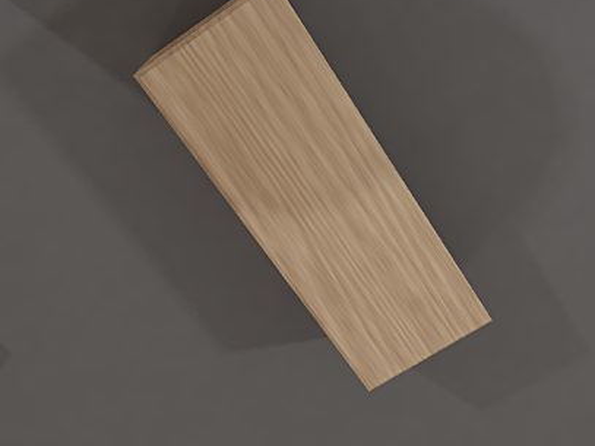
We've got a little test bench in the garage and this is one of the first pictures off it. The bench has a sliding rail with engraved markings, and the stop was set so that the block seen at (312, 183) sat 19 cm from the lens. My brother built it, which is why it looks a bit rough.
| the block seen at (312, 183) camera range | 19 cm |
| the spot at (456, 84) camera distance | 21.9 cm |
